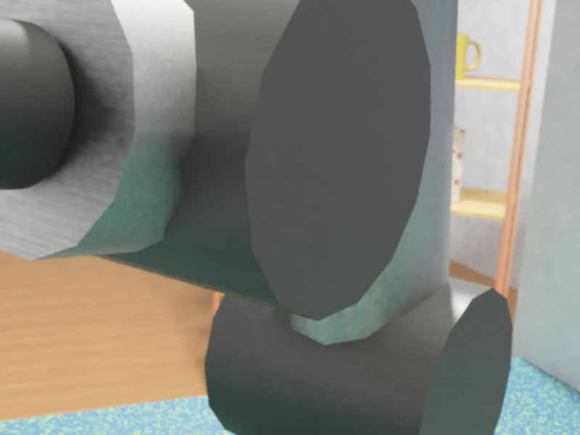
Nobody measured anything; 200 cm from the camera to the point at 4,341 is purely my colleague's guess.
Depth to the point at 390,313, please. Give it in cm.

~37.9 cm

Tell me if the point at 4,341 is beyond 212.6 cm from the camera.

yes

